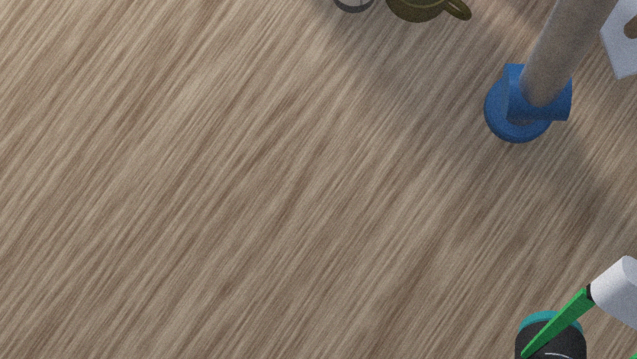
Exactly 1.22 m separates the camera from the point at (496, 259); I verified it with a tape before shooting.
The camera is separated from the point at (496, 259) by 1.22 m.
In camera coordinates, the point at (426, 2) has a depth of 1.24 m.
